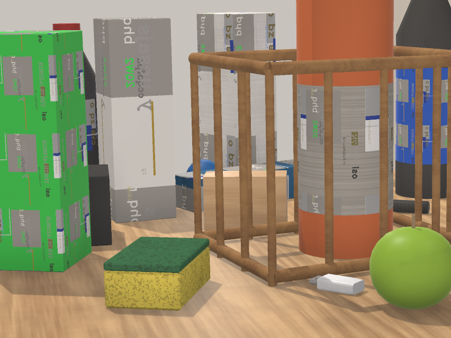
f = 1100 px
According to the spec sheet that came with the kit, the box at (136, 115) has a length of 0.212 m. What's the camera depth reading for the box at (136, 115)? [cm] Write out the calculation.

Actual size ≈ 21.2 cm (given)
Opposite edges: (131, 17), (137, 220)
Size in the image = √((137 - 131)² + (220 - 17)²) = 203 px
Distance = focal length × actual size / size in the image = 1100 × 21.2 / 203 = 114.9 cm
